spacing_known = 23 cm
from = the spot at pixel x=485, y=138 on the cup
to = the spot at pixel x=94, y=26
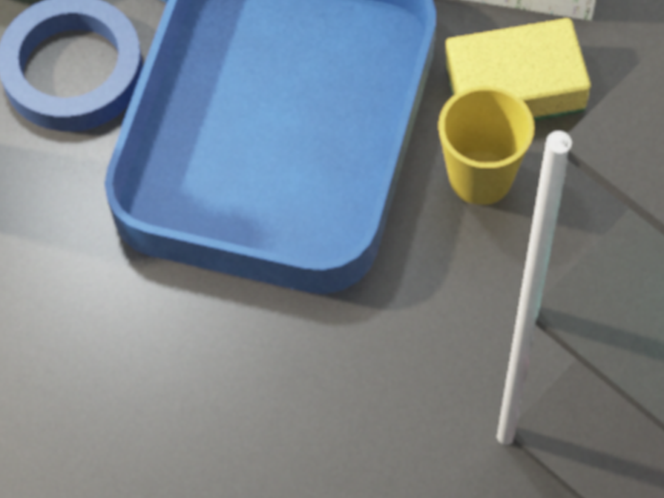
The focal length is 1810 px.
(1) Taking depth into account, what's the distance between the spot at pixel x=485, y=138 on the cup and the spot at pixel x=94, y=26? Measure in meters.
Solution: It's 0.23 meters.
